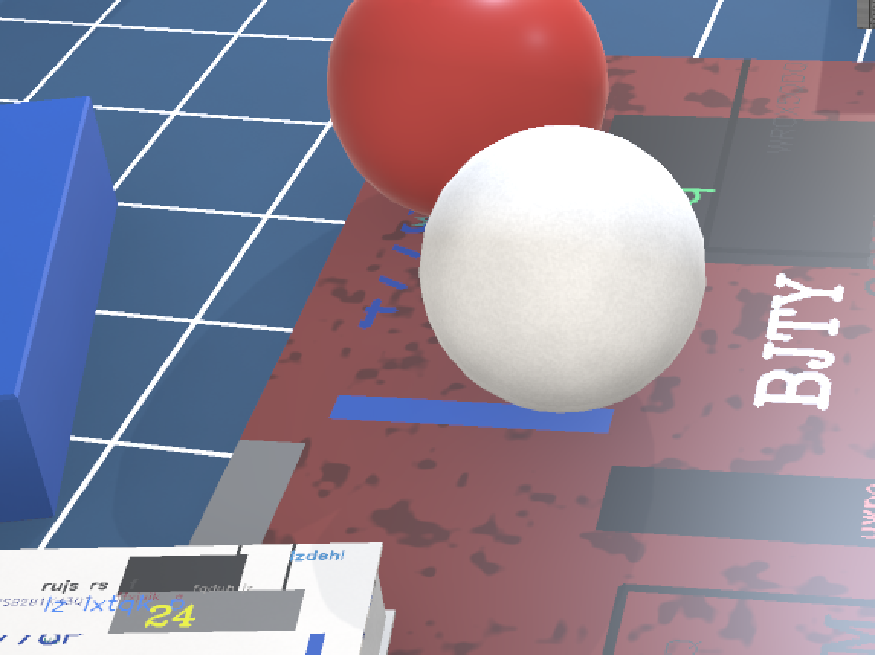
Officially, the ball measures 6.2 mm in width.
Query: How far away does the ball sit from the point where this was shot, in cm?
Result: 43.3cm.
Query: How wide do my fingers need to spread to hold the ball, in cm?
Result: About 6.2cm, going by the photo. Is 6.2 mm a typo?
